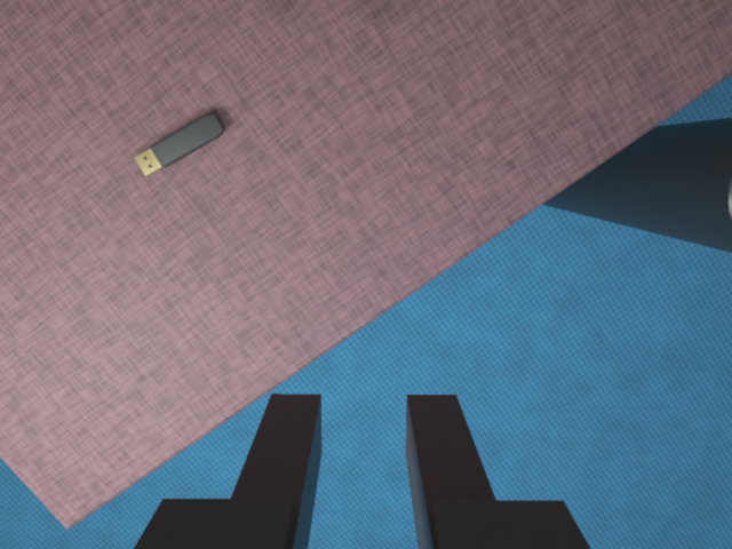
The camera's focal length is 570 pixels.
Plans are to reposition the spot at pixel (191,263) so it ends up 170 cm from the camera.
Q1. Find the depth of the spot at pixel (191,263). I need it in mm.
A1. 348 mm

